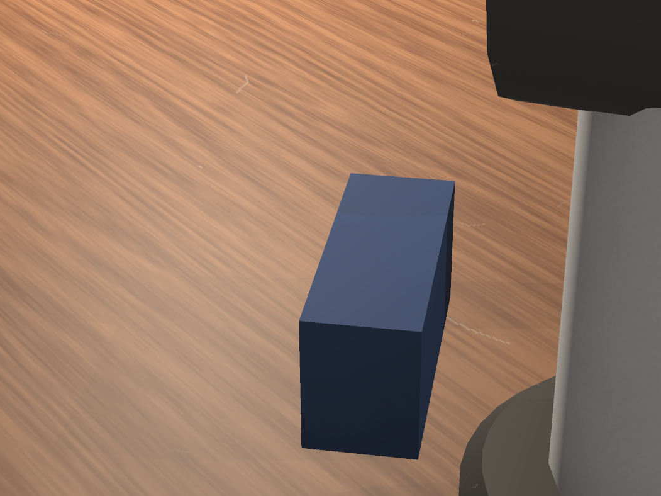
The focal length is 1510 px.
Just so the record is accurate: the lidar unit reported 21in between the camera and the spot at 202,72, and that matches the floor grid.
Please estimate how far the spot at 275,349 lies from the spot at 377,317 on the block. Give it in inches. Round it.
2
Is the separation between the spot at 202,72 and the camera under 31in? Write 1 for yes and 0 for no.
1
